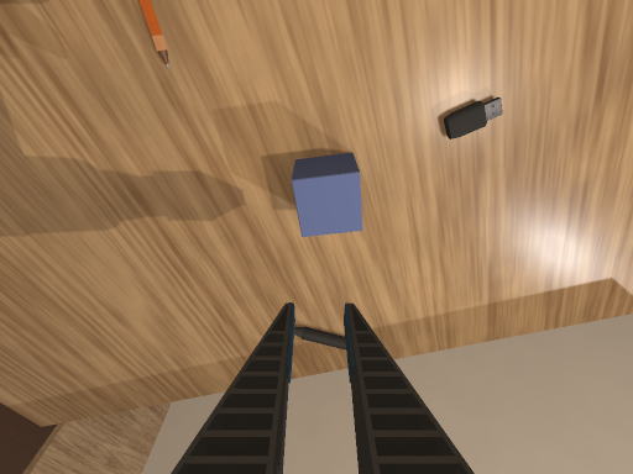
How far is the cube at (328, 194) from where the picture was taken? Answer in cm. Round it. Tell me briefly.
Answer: Measured from the camera, the cube at (328, 194) is 20 centimeters away.
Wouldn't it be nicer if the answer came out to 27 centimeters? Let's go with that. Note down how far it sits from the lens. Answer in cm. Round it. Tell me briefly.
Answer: Seen from the camera, the cube at (328, 194) lies at a depth of 20 centimeters.
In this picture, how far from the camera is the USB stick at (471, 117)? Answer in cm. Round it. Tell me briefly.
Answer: The range from the camera to the USB stick at (471, 117) is 20 centimeters.
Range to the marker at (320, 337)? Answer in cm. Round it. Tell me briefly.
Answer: In camera coordinates, the marker at (320, 337) has a depth of 33 centimeters.
